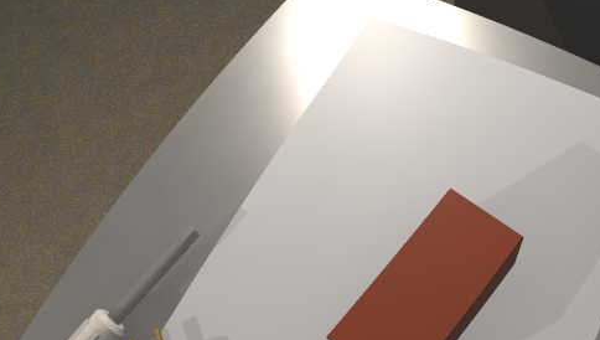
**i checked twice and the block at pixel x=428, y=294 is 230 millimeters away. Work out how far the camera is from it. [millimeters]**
230

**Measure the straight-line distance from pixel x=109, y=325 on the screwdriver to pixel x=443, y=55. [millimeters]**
261

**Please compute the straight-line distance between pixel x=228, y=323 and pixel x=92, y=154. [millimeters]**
1390

